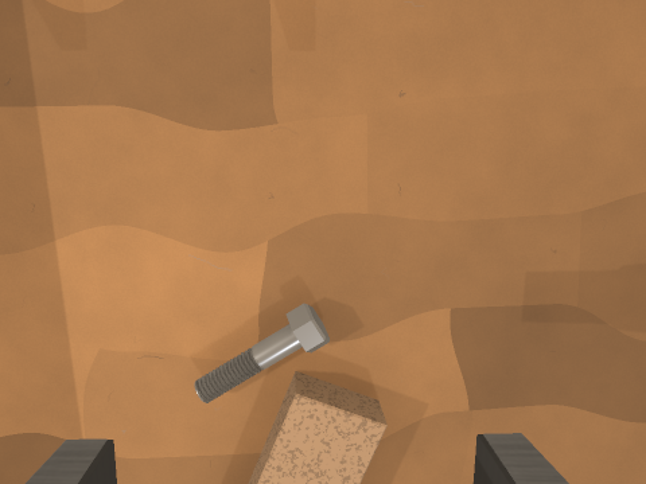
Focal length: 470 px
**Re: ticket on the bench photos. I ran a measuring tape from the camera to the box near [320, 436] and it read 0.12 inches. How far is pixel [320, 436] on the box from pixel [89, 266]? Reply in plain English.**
Straight line: 5 inches.

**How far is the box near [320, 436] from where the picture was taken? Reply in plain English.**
0.12 inches can't be right. It looks like about 7.9 inches.

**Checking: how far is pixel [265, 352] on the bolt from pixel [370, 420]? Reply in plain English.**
2.1 inches or so.

